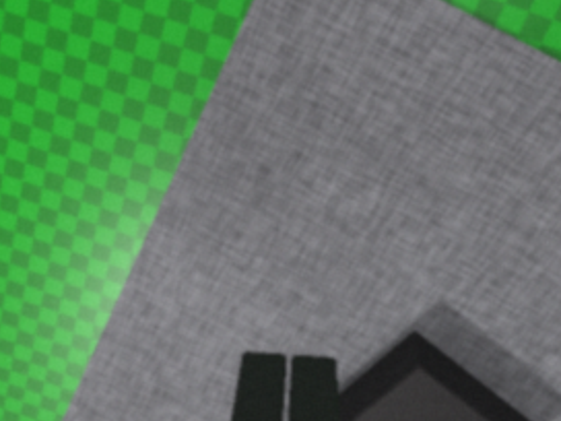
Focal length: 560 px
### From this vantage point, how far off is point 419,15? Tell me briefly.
Roughly 19.5 cm.

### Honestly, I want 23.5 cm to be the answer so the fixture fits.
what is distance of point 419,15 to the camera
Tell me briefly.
Somewhere near 19.5 cm.

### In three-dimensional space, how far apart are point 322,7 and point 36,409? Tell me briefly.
About 25.9 cm.

